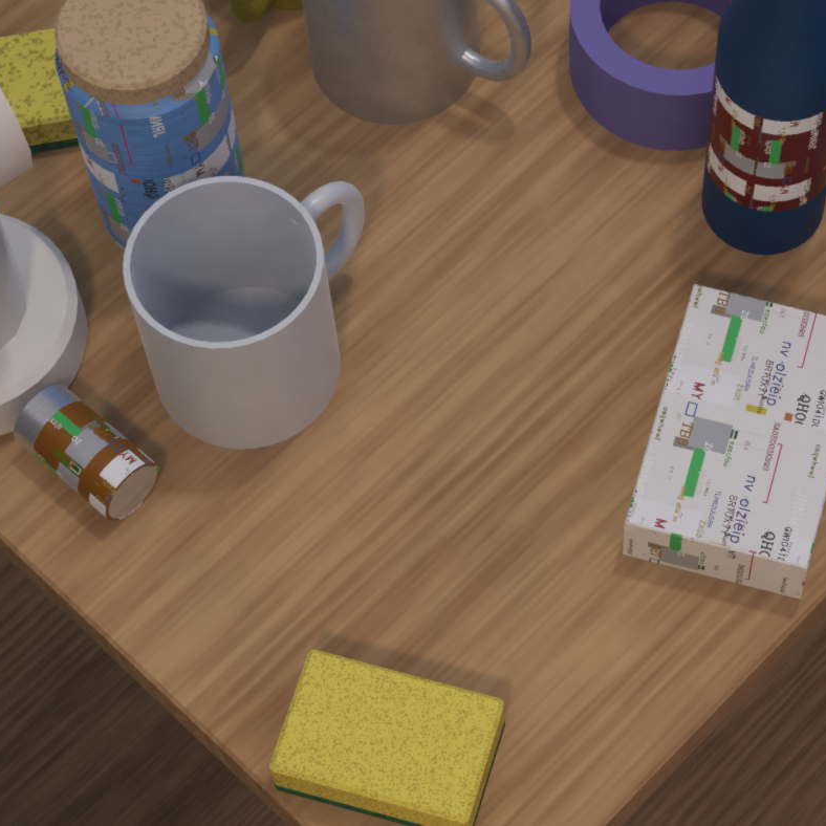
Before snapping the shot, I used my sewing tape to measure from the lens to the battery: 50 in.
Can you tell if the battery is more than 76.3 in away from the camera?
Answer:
Nope.
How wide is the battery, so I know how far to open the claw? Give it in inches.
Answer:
1.5
